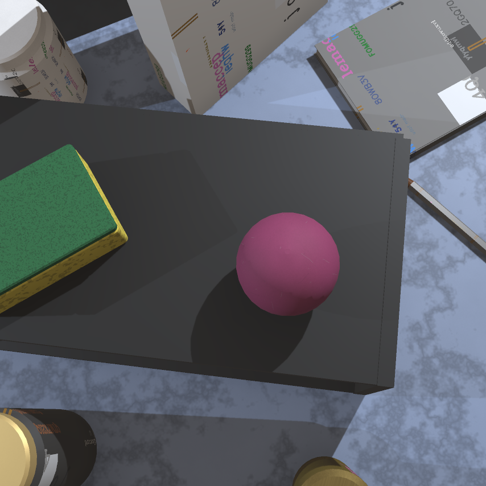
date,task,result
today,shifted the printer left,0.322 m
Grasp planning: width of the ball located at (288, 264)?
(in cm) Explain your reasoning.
Distance from the camera ≈ 36.5 cm
Edges: (236, 264), (339, 264)
Size in pixels = 339 − 236 = 103 px
Focal length ≈ 640 px
Real size = distance from the camera × size in pixels / focal length = 36.5 × 103 / 640 = 5.9 cm
